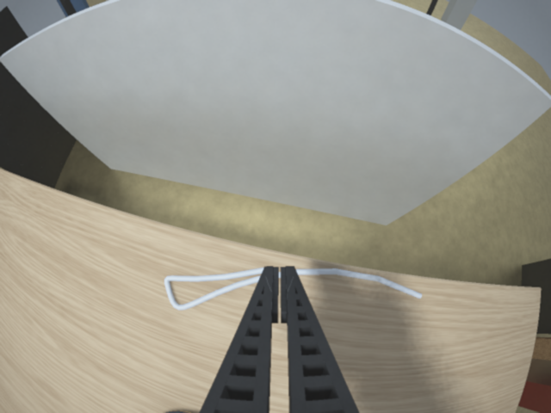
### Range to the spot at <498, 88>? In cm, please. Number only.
22.8

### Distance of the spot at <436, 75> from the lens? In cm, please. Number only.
26.8

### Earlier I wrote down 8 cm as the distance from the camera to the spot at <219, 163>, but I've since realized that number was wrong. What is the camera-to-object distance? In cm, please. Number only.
74.7

